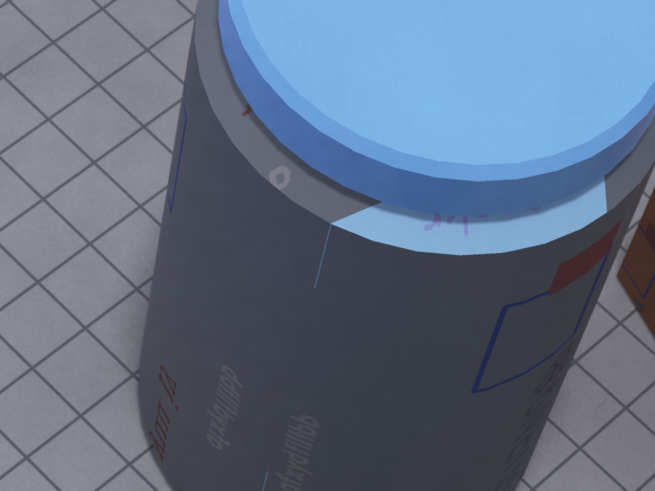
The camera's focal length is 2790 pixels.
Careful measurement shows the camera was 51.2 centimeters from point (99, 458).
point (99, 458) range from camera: 51.2 centimeters
